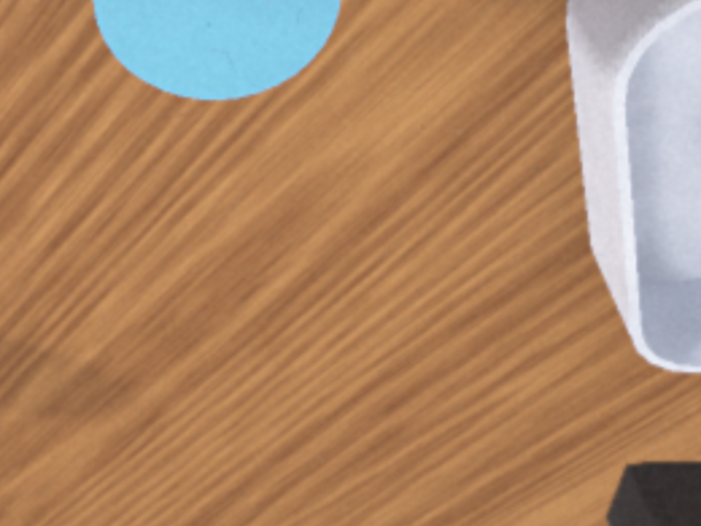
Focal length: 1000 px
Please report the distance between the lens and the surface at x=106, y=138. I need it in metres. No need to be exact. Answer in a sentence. The distance between the lens and the surface at x=106, y=138 is 0.3 m.
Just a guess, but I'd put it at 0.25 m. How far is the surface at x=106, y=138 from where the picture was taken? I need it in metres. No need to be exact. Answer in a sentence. The depth of the surface at x=106, y=138 is 0.3 m.
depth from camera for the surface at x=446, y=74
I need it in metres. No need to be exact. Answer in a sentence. In camera coordinates, the surface at x=446, y=74 has a depth of 0.3 m.
